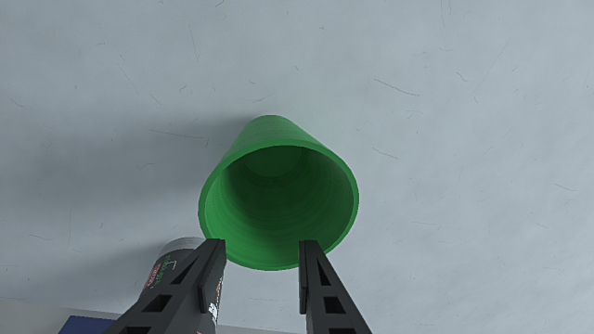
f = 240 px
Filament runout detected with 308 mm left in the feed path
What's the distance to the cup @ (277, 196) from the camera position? approximately 183 mm
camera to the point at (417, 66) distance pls approximately 185 mm
